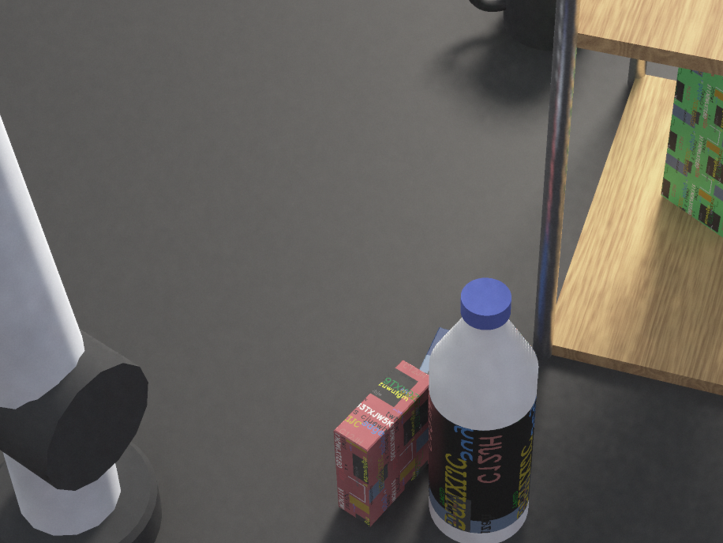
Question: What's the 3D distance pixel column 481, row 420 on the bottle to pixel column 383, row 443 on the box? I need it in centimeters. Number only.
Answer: 9.1

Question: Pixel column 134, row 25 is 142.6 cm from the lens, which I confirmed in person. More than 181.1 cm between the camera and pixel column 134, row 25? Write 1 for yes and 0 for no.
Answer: 0

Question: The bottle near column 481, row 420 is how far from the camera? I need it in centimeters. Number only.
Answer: 98.1

